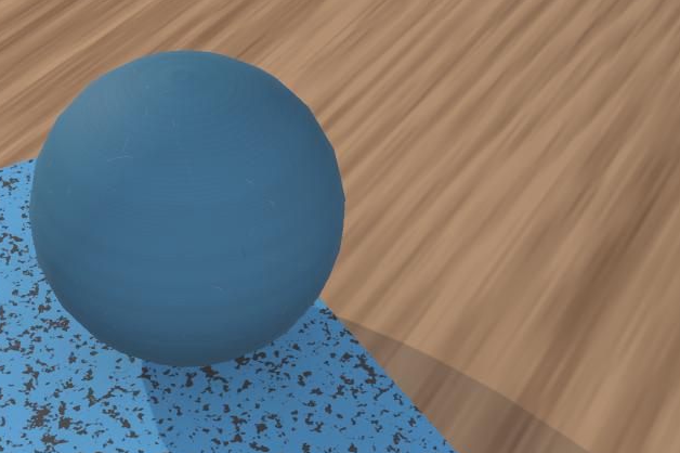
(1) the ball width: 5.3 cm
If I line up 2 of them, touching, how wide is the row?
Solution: 10.6 cm
